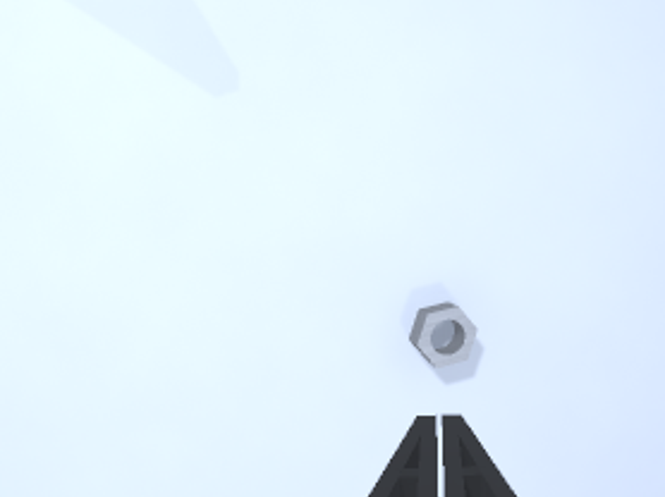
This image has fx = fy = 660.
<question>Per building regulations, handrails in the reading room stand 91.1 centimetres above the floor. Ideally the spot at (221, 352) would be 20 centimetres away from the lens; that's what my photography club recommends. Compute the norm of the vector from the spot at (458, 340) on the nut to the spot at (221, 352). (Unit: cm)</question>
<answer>8.1 centimetres</answer>
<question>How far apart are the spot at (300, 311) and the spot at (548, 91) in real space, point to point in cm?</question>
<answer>11.9 centimetres</answer>
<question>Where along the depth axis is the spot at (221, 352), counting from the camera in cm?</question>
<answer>21.4 centimetres</answer>
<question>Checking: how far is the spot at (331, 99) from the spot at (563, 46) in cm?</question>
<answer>9 centimetres</answer>
